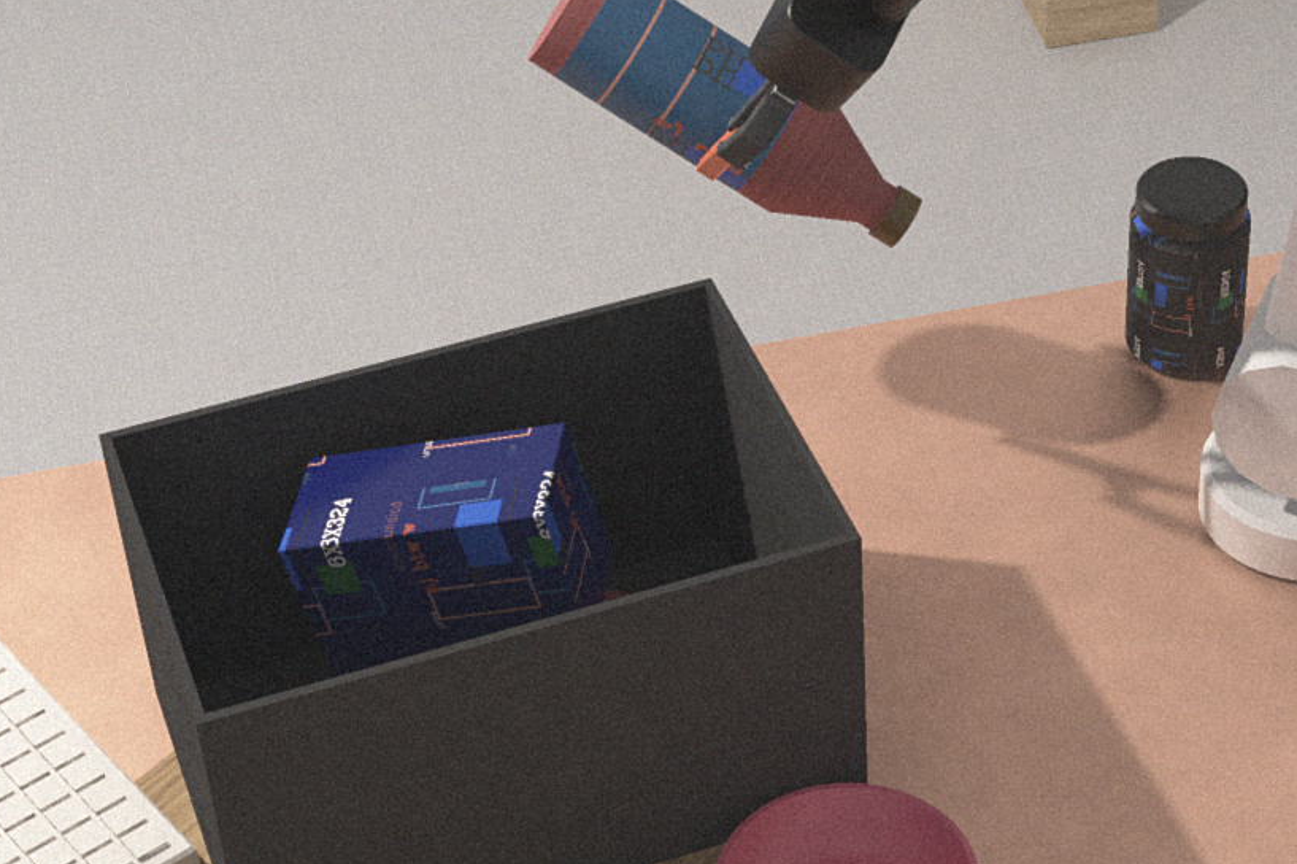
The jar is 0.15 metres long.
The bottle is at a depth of 2.15 metres.
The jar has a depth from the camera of 2.27 metres.
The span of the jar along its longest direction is 0.15 metres.
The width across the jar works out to 0.08 metres.
